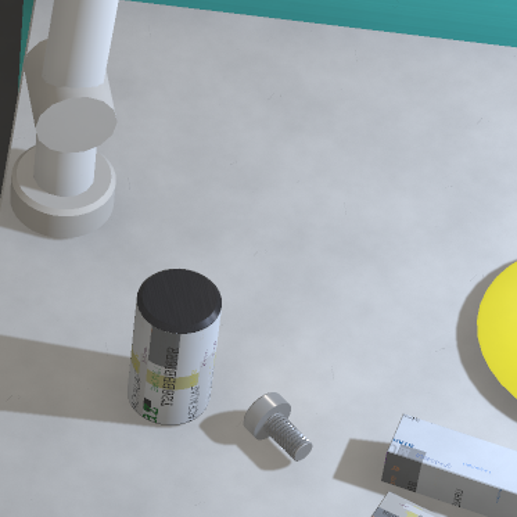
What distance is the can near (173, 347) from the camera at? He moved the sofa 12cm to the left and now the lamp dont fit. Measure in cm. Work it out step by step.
True size ≈ 6.5 cm
Edges: (132, 342), (214, 351)
Size in pixels = √((214 - 132)² + (351 - 342)²) = 82 px
Focal length ≈ 3370 px
Distance = focal length × true size / size in pixels = 3370 × 6.5 / 82 = 267.1 cm
